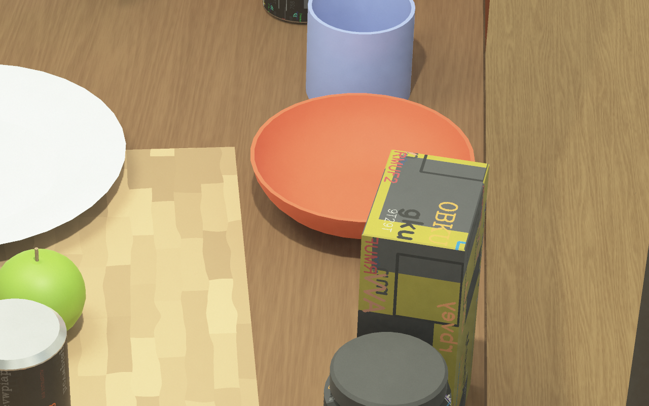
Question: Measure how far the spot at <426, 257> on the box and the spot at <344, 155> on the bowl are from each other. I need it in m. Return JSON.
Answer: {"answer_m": 0.38}

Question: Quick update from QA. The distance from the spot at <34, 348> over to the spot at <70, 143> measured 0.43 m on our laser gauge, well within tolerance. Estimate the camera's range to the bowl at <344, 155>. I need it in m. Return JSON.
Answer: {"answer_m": 1.83}

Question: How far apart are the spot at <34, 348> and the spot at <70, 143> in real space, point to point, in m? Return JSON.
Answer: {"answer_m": 0.43}

